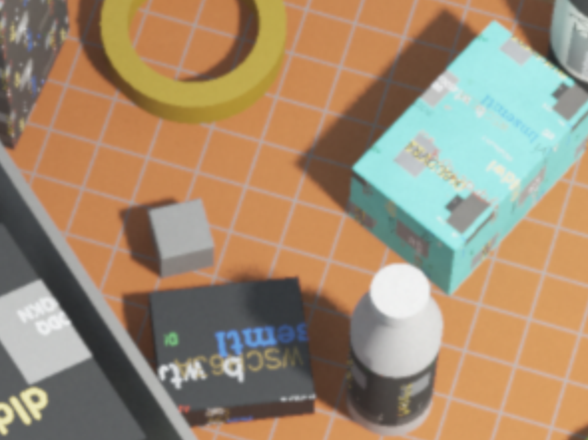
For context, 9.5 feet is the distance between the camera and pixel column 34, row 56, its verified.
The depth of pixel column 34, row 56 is 9.5 feet.
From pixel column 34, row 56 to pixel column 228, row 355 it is 0.8 feet.
